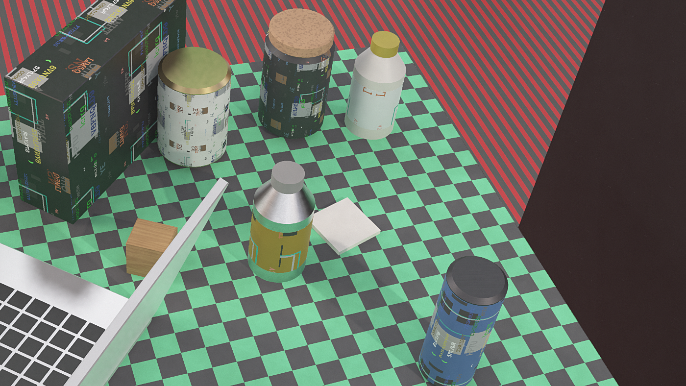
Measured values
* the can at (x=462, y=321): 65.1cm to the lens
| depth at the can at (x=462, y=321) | 65.1cm. |
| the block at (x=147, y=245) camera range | 71.8cm. |
